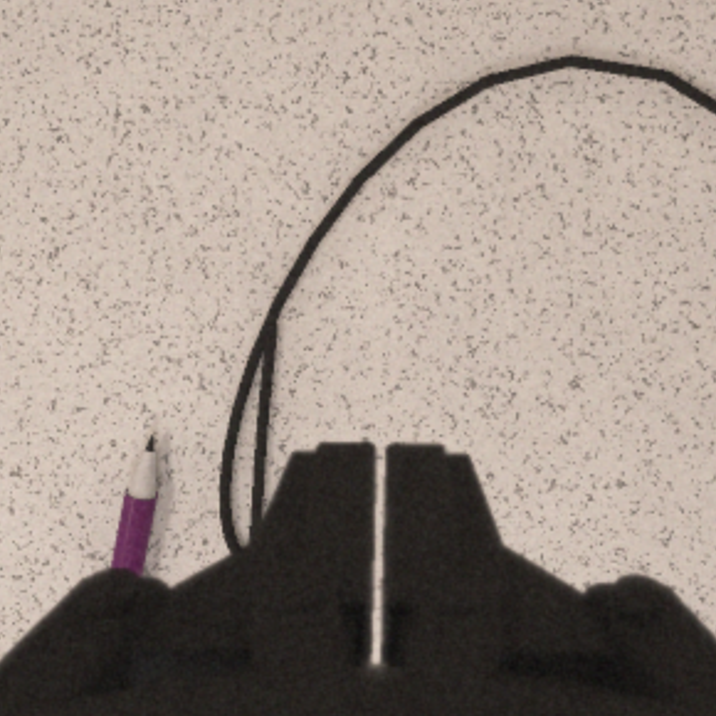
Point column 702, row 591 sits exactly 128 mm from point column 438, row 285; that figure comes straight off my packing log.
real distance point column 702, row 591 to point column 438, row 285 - 128 mm
